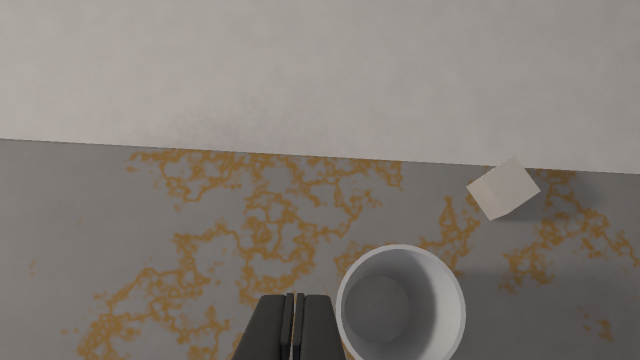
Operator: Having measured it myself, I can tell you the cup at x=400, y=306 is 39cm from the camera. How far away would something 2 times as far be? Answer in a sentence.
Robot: Going by the figure you gave, it's 78cm.
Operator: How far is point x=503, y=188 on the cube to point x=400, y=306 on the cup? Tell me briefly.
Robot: 11.5cm
